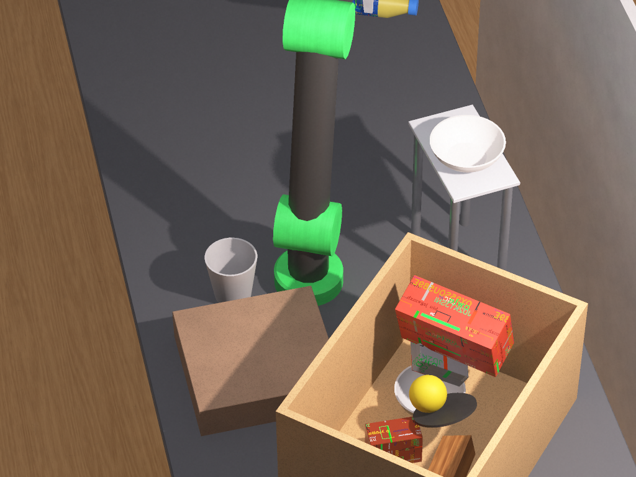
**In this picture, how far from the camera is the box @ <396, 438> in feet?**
Approx. 10.8 ft.

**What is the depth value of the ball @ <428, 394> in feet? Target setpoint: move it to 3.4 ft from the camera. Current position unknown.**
Approx. 10.7 ft.

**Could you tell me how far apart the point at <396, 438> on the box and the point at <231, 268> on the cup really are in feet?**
Approx. 1.5 ft.

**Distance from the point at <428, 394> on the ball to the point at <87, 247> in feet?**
Approx. 5.2 ft.

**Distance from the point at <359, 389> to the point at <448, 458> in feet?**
Approx. 0.8 ft.

